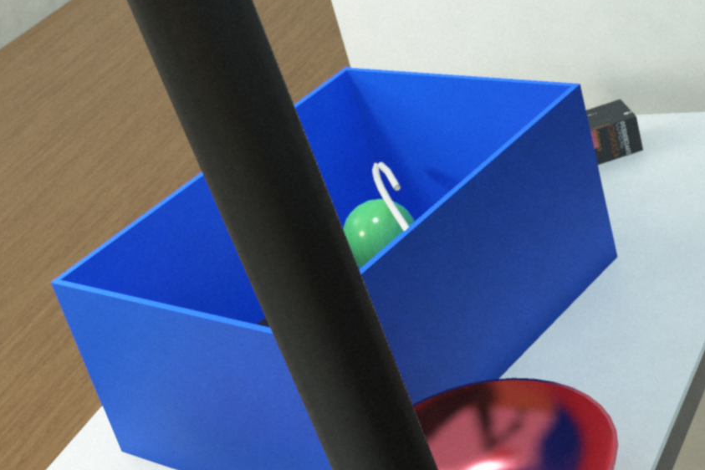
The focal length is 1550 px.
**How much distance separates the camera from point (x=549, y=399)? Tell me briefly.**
1133 millimeters from the camera.

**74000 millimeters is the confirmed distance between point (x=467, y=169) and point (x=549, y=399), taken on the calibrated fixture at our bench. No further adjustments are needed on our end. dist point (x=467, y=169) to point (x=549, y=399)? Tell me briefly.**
Roughly 336 millimeters. The 74000 millimeters figure must have the wrong number or unit.

